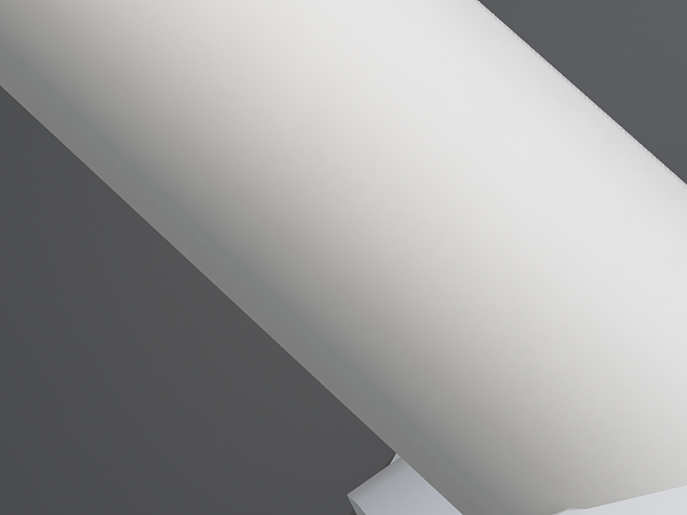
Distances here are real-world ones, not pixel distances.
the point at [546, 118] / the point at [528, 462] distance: 7 cm
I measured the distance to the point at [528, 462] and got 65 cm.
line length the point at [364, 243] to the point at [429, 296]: 1.7 cm
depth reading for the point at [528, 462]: 65 cm
